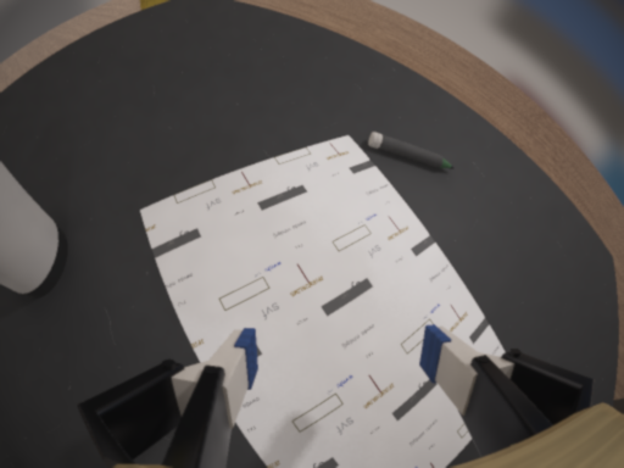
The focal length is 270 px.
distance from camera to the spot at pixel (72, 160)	0.19 m.
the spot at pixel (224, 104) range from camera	0.26 m.
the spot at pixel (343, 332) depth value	0.18 m.
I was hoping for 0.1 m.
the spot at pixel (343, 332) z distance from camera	0.18 m.
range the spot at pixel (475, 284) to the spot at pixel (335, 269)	0.14 m.
